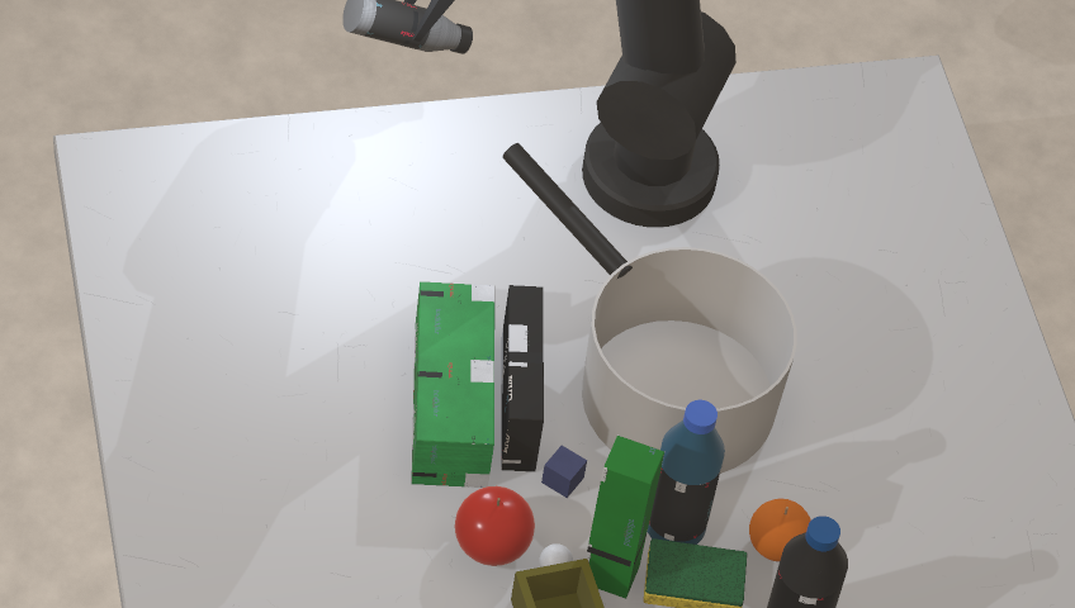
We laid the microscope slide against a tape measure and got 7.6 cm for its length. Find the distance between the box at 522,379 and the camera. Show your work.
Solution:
True size ≈ 18.1 cm
Edges: (522, 286), (522, 470)
Size in pixels = 470 - 286 = 184 px
Focal length ≈ 3210 px
Depth = focal length × true size / size in pixels = 3210 × 18.1 / 184 = 315.8 cm
